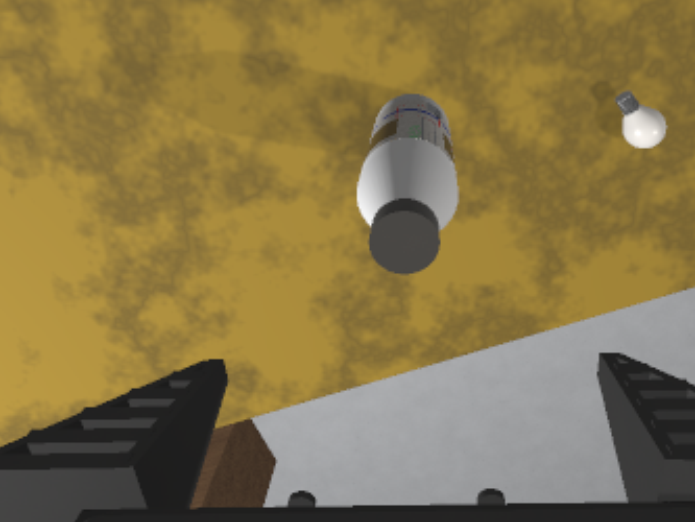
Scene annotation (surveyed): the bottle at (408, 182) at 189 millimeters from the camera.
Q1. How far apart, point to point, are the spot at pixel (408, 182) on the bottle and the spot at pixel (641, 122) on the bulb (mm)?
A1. Approx. 139 millimeters.

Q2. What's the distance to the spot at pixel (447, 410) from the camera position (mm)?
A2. Approx. 1268 millimeters.

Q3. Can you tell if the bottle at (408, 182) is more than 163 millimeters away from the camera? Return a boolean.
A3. True

